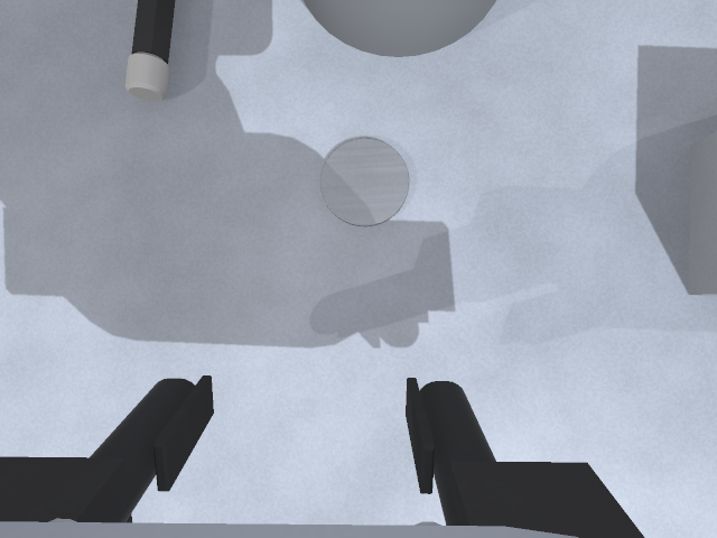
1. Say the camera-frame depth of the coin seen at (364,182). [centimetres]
12.8
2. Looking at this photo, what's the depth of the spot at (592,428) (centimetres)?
12.2
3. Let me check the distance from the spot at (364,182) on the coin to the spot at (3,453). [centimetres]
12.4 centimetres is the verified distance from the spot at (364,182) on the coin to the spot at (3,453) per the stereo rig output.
12.4
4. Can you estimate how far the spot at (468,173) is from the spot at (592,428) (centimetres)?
7.6
